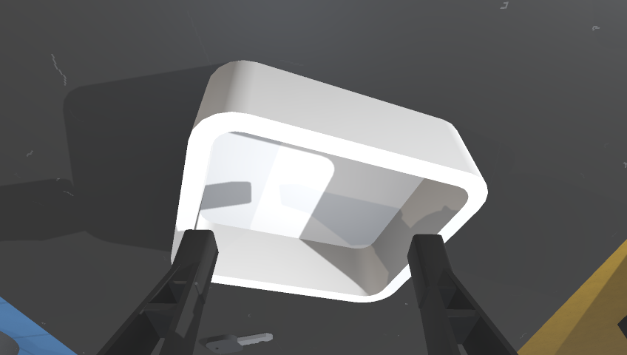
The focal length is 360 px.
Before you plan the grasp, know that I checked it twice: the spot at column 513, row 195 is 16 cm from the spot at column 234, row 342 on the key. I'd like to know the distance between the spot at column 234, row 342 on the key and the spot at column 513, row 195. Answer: 16 cm
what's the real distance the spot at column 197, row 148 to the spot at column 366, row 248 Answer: 8.5 cm
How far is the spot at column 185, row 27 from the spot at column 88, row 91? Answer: 3.2 cm
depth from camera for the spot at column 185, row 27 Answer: 8.1 cm
